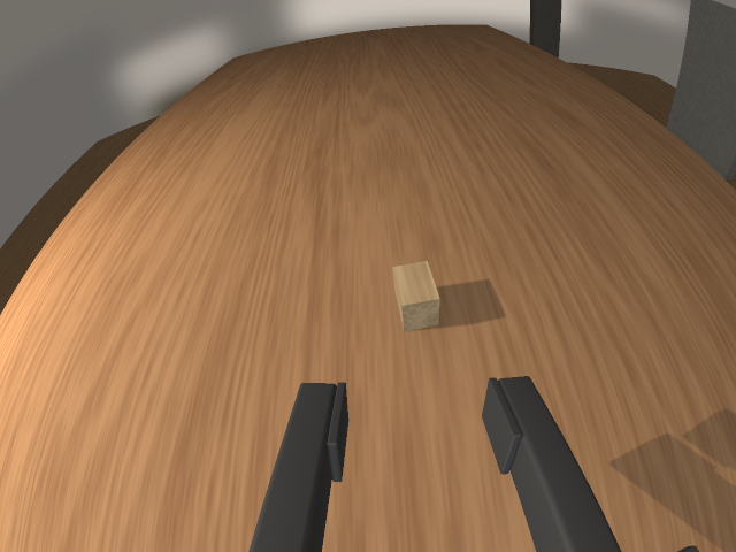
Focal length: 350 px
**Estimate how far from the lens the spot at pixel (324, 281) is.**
About 24.1 cm.

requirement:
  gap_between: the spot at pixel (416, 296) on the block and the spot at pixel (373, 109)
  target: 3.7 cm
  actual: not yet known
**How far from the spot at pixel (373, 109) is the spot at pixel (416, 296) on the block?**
About 35.4 cm.

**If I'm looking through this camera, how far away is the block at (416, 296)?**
About 19 cm.

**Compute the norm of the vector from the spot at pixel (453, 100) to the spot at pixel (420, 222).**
About 28.3 cm.

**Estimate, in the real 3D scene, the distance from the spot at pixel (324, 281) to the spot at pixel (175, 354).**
About 11.8 cm.

